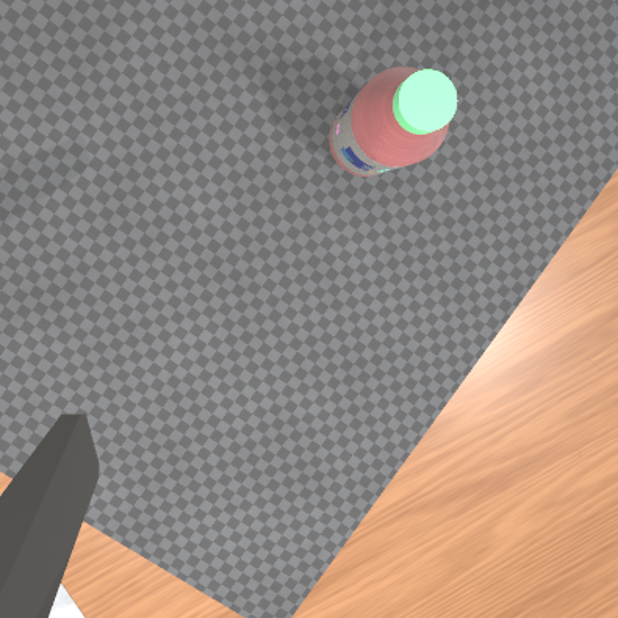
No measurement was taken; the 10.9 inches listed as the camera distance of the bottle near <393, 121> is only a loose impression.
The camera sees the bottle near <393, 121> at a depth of 13.2 inches.
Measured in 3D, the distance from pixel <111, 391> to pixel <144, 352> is 1.5 inches.
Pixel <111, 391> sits 19.1 inches from the camera.
